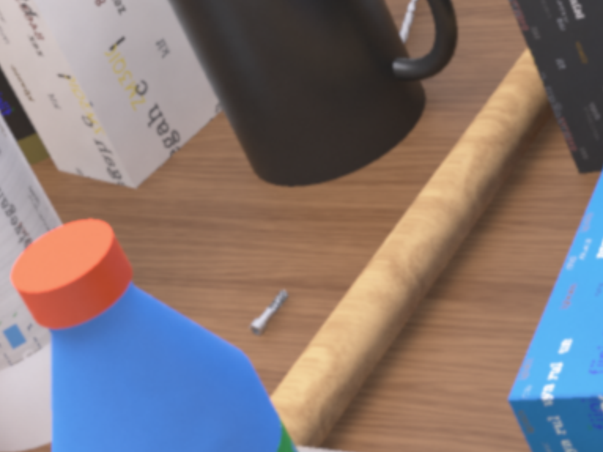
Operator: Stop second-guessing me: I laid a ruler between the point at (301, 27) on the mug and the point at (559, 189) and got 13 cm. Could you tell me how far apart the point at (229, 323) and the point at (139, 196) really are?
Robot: roughly 13.5 cm
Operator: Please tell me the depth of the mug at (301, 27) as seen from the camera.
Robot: roughly 91.4 cm
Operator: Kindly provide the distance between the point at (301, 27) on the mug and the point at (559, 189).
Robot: 13 cm
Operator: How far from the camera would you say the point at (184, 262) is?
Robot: roughly 94.8 cm
